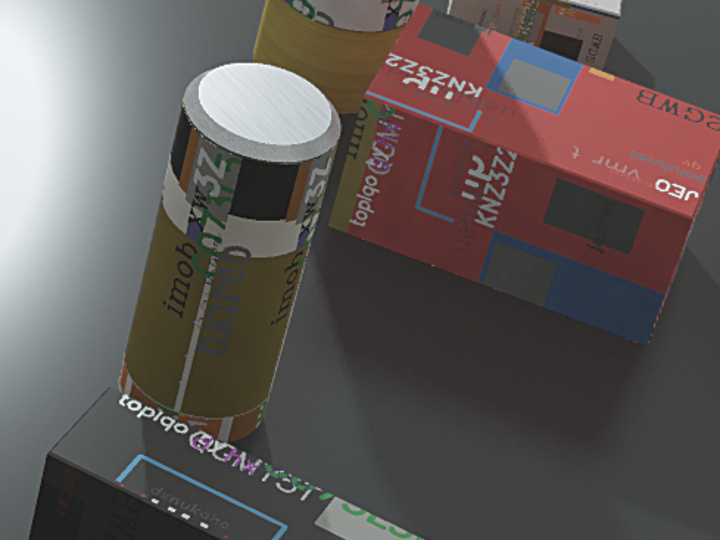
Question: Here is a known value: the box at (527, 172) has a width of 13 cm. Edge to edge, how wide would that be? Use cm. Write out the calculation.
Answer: Physical size = 13.0 cm (given)
There's nothing to calculate: the width is 13.0 cm.
